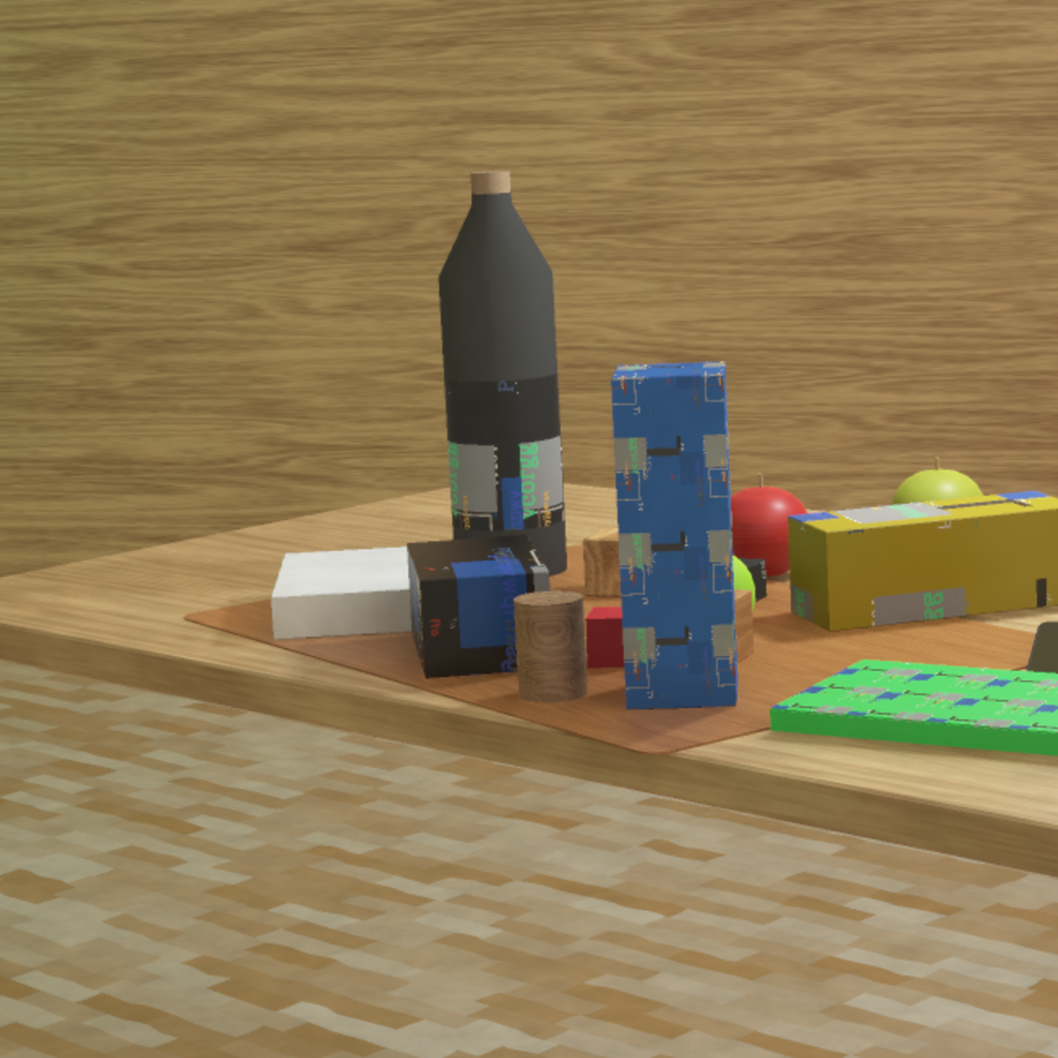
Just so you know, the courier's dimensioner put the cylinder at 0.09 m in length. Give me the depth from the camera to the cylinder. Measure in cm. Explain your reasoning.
Real span = 9.0 cm (given)
Edges: (548, 591), (554, 701)
Span in pixels = √((554 − 548)² + (701 − 591)²) = 110 px
Focal length ≈ 2800 px
Depth = focal length × real span / span in pixels = 2800 × 9.0 / 110 = 229.1 cm
